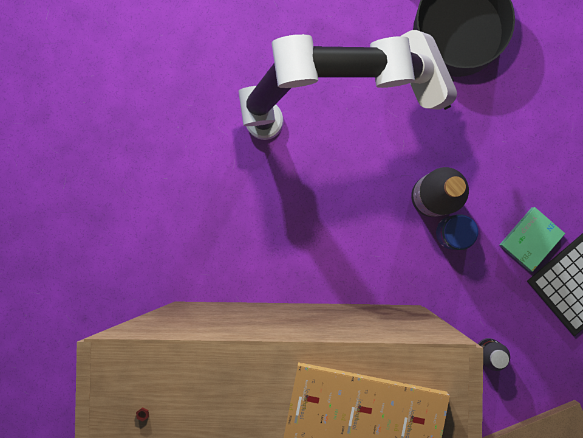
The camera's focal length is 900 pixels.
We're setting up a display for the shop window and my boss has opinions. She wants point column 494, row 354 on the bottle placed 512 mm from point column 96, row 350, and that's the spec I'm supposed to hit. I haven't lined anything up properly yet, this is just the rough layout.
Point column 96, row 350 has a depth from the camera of 1032 mm.
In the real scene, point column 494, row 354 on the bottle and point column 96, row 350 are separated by 746 mm, point to point.
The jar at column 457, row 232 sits 1515 mm from the camera.
